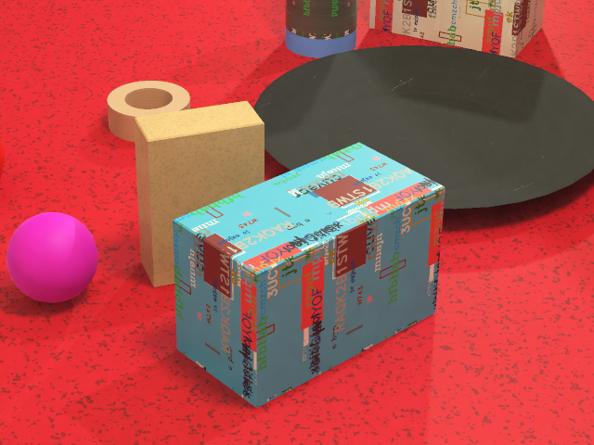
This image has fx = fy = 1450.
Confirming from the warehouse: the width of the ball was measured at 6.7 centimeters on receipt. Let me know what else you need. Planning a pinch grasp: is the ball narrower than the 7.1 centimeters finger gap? Yes
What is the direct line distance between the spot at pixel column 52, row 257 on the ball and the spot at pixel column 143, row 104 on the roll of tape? 34.2 centimeters
